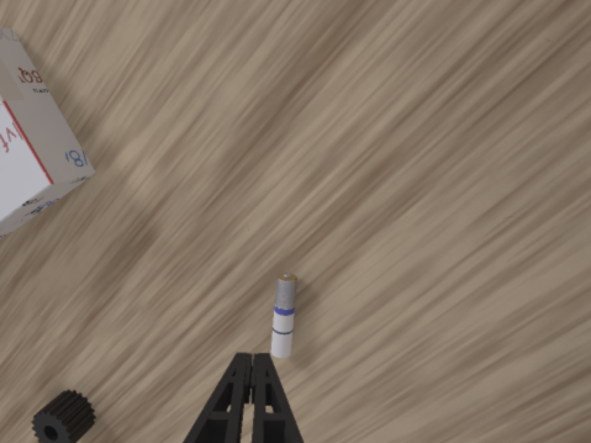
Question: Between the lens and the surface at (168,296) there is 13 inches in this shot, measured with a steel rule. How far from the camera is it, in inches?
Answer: That's 13 inches.

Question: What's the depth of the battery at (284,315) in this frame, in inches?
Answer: The depth is 11.5 inches.

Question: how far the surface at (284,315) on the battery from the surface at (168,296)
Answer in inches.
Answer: I get 3.7 inches.

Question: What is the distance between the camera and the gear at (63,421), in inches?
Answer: The depth is 14.1 inches.

